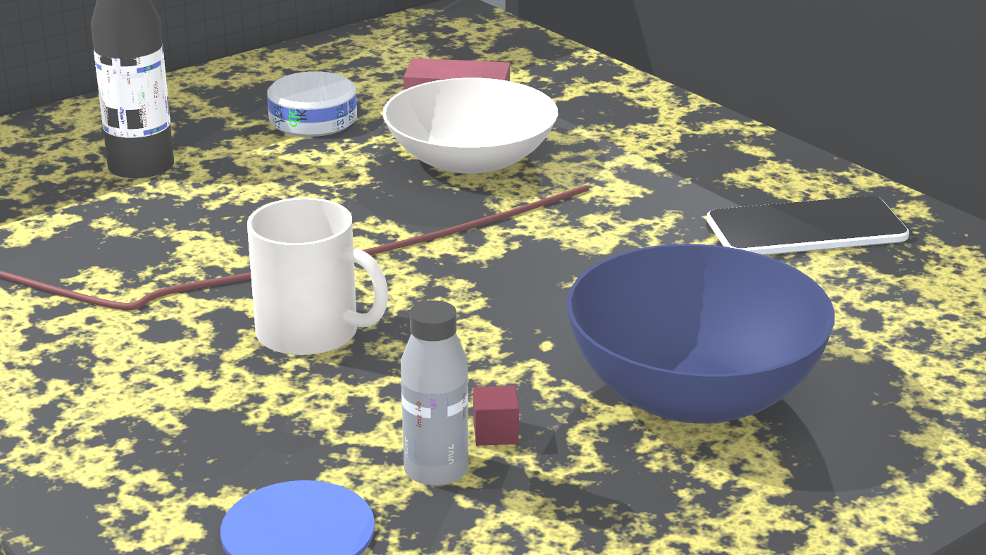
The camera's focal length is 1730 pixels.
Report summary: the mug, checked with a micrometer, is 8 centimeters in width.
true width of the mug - 8 centimeters
